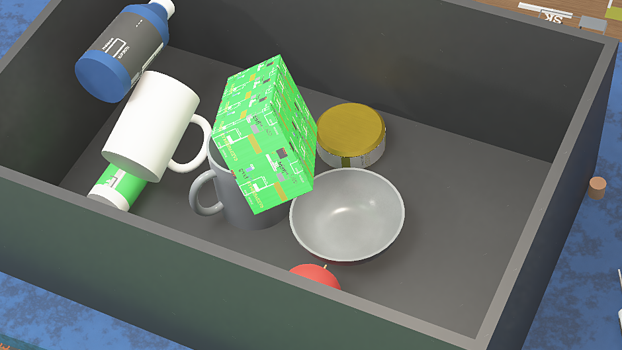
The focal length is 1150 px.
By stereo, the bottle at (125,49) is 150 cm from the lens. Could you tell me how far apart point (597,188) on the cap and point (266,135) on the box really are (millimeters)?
509
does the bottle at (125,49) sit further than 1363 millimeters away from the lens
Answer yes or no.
yes
